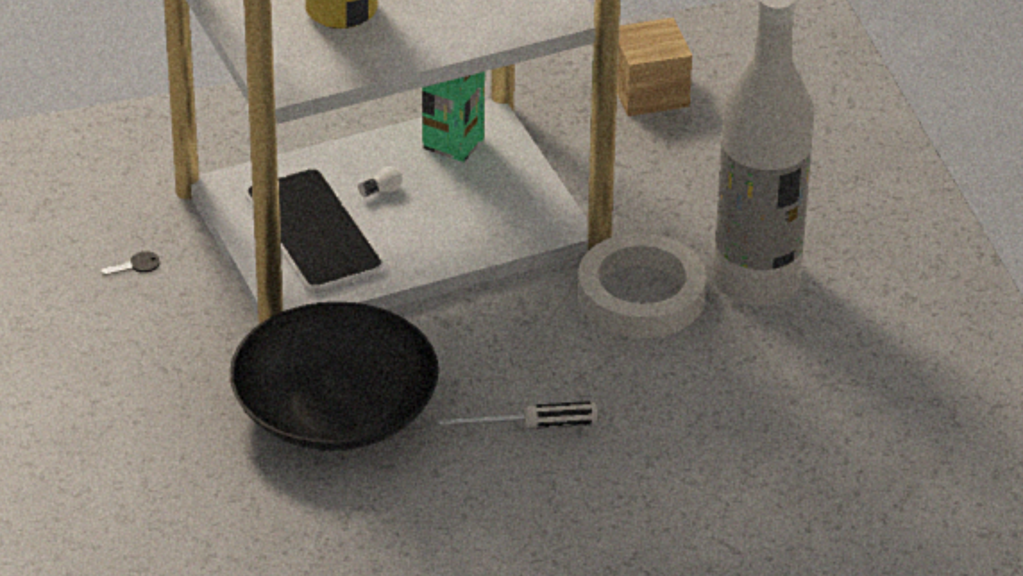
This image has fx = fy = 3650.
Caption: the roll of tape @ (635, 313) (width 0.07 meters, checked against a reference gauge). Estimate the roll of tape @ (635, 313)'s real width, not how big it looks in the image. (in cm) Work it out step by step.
Real size = 7.0 cm, as given
No estimate is needed, so the answer is 7.0 cm.
